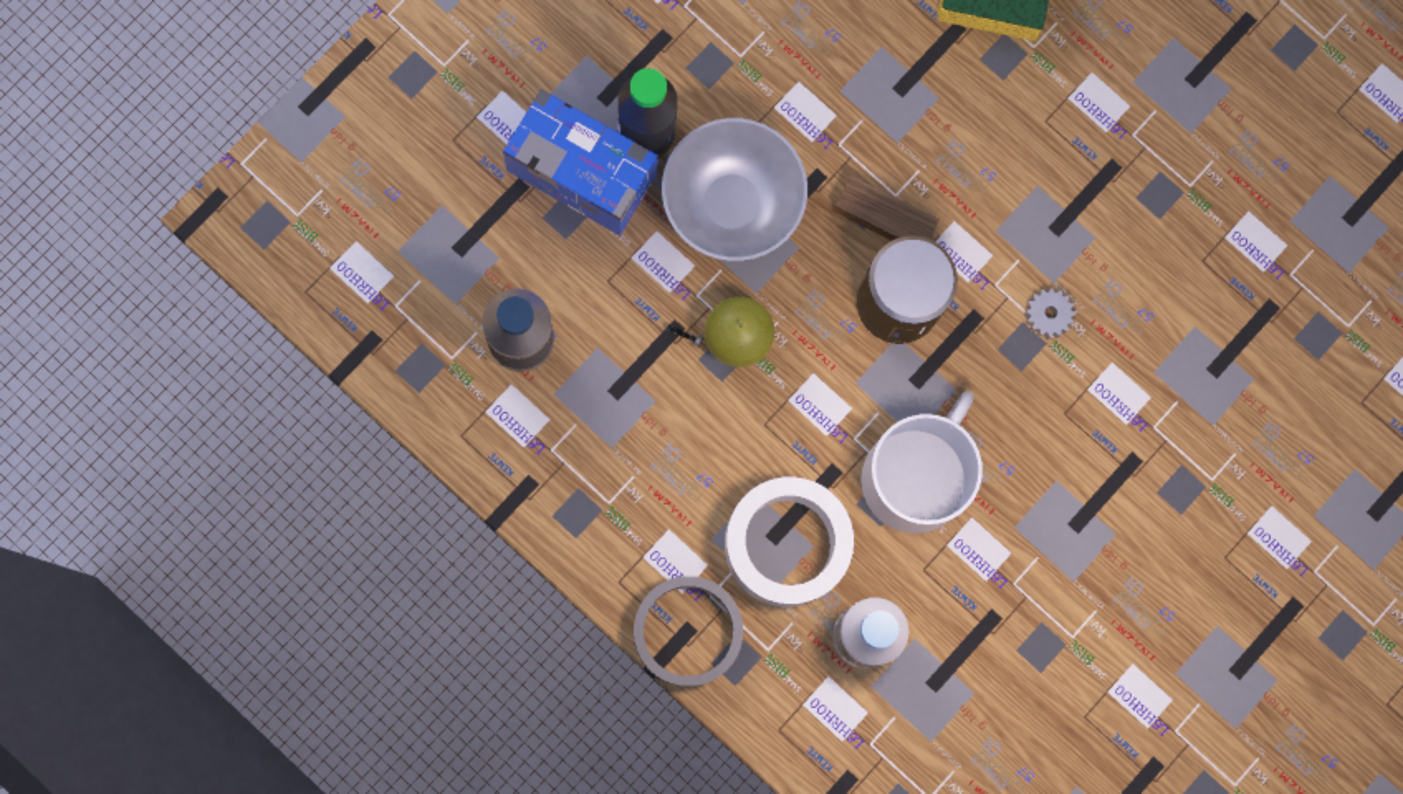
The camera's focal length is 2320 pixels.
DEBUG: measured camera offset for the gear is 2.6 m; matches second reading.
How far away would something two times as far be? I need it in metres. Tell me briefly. It works out to 5.2 m.
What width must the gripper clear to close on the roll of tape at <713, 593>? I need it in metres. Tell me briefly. 0.1 m wide.
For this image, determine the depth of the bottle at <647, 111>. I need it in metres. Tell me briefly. The camera is 2.5 m from the bottle at <647, 111>.
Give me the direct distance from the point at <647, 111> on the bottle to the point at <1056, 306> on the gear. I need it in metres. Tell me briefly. It comes to 0.5 m.
